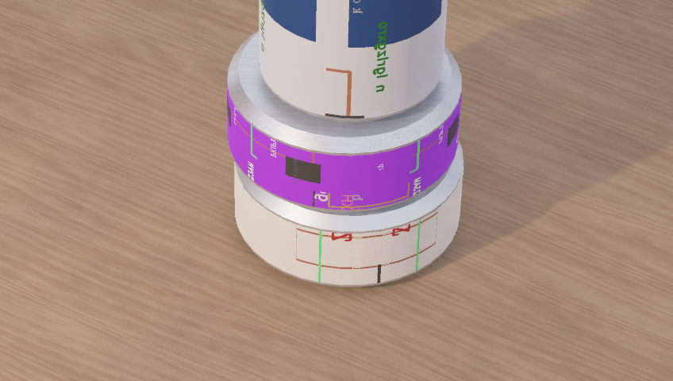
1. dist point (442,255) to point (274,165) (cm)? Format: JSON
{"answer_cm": 8.4}
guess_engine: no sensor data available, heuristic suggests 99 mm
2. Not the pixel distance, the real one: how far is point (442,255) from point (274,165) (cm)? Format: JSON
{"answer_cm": 8.4}
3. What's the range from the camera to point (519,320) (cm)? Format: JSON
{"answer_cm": 87.4}
